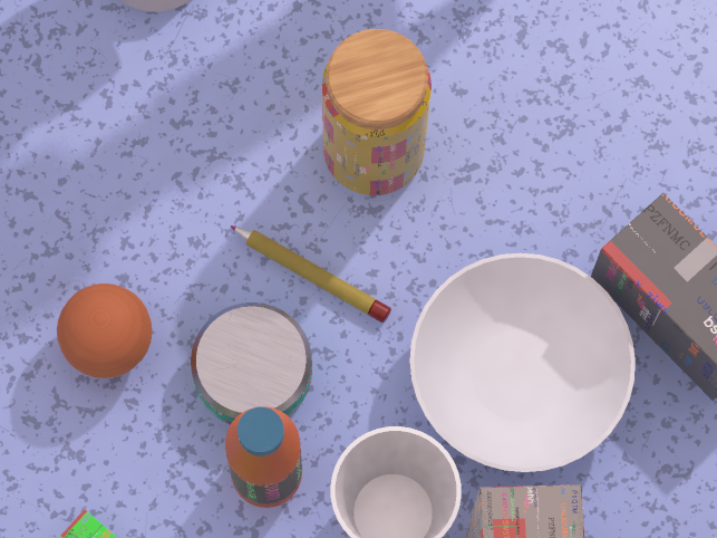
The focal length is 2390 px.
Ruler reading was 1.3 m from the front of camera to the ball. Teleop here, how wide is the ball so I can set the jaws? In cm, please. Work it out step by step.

Depth = 130.0 cm, as given
Opposite edges: (57, 330), (152, 330)
Size in pixels = 152 - 57 = 95 px
True size = depth · size in pixels / focal length = 130.0 · 95 / 2390 = 5.2 cm
